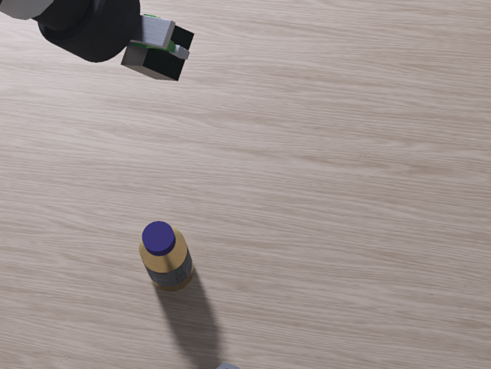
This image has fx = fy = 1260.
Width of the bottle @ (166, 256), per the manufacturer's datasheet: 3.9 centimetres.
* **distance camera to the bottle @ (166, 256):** 106 centimetres.
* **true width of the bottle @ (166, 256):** 3.9 centimetres.
